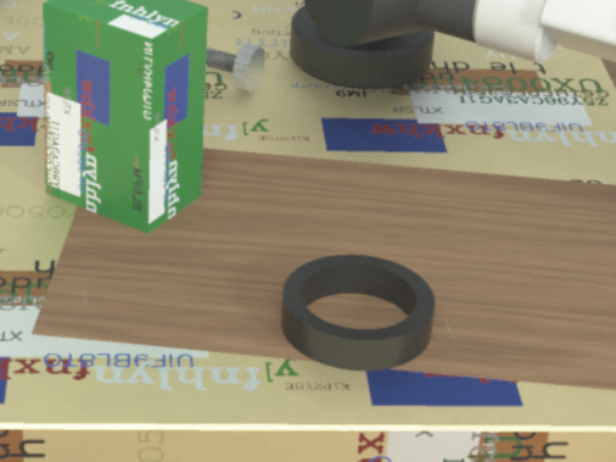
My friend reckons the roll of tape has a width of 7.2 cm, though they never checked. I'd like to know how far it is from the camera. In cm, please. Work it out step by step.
Real span ≈ 9.8 cm
Edges: (281, 306), (433, 319)
Span in the image = √((433 - 281)² + (319 - 306)²) = 153 px
Focal length ≈ 1750 px
Depth = focal length × real span / span in the image = 1750 × 9.8 / 153 = 112.1 cm
